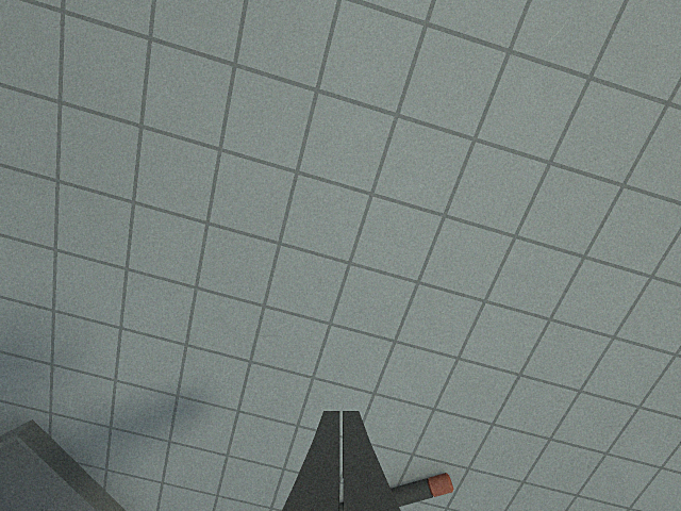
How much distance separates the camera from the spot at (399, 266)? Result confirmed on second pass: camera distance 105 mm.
105 mm.
